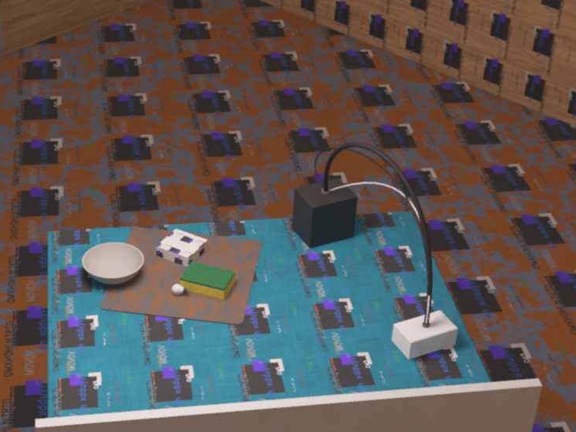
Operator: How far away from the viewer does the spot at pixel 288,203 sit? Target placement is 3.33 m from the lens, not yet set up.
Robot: 4.55 m.
